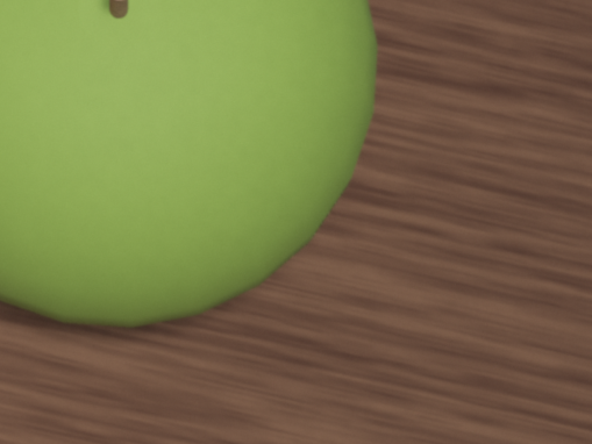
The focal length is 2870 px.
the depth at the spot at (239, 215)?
389 millimeters.
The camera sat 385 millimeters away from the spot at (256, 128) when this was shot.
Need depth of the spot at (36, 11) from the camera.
380 millimeters.
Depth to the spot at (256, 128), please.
385 millimeters.
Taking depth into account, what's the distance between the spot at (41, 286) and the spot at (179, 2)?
45 millimeters.
